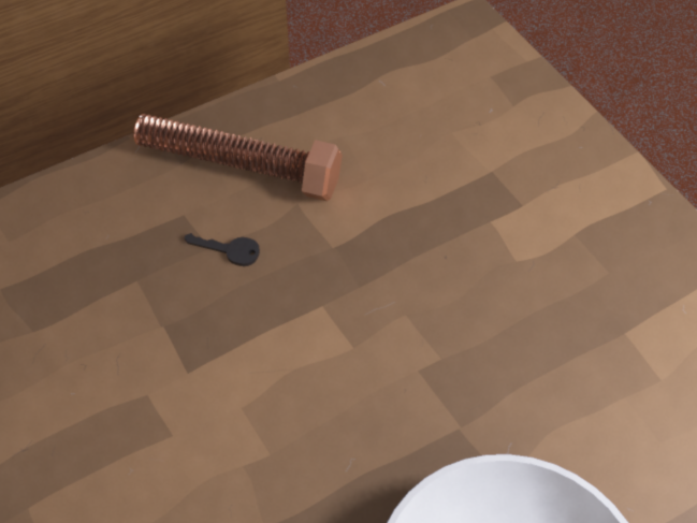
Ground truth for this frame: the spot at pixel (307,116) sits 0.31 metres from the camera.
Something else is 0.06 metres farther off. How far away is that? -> 0.37 metres
